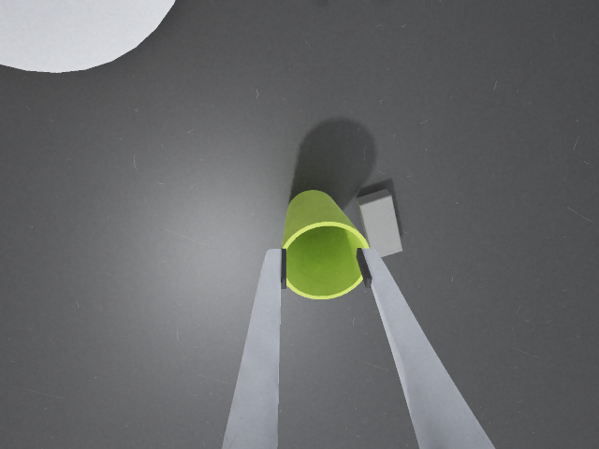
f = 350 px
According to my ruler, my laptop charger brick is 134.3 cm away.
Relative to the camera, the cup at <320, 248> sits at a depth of 30.7 cm.
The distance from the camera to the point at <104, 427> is 43 cm.
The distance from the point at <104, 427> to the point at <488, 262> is 48.8 cm.
